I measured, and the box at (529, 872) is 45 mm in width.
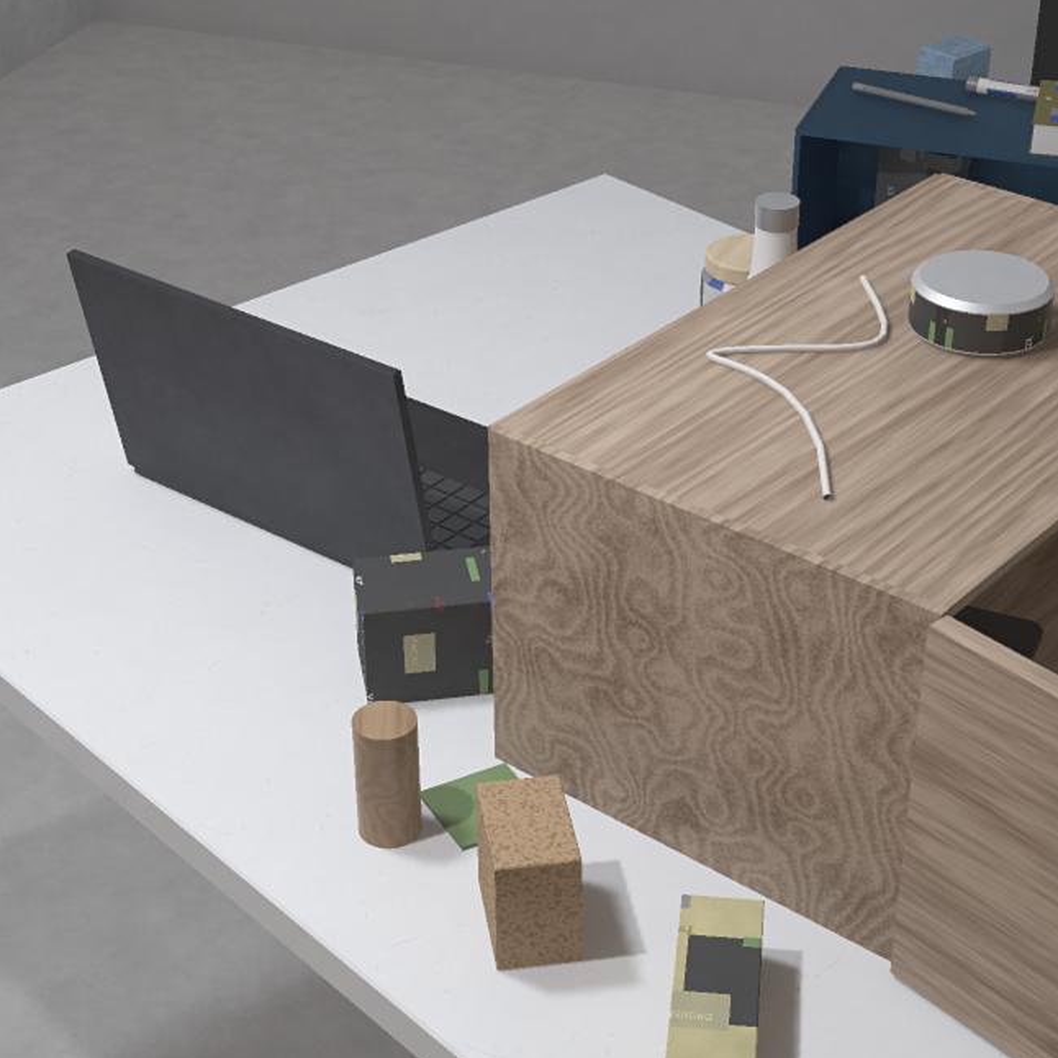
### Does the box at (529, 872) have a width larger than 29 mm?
yes

